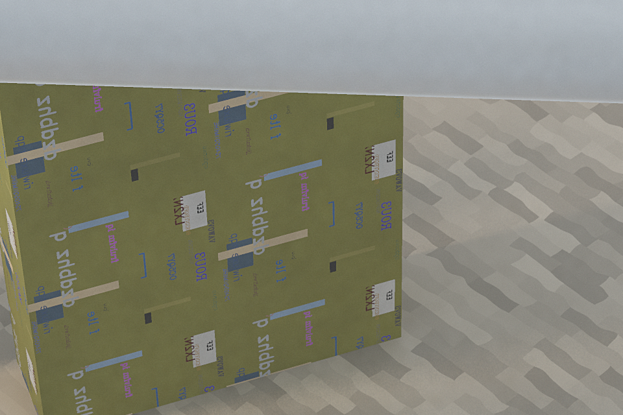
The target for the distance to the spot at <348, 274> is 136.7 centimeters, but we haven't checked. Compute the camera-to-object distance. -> approximately 134.7 centimeters
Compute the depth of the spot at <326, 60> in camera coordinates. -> approximately 104.2 centimeters
